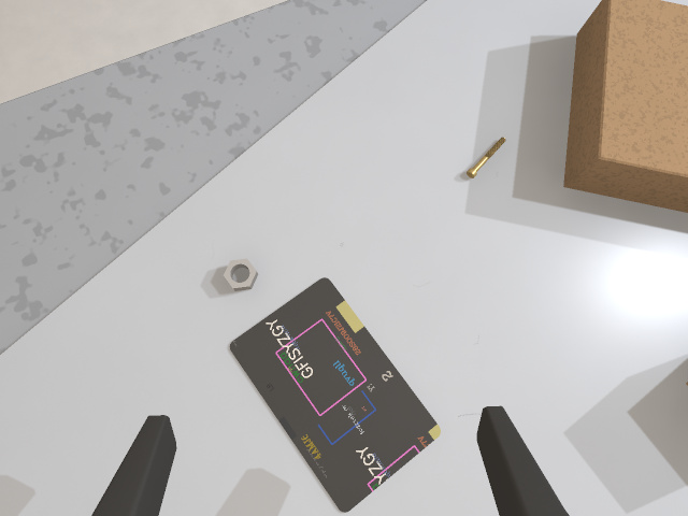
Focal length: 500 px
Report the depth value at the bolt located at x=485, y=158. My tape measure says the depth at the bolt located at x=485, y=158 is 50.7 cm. The stated value is 50.7 cm.
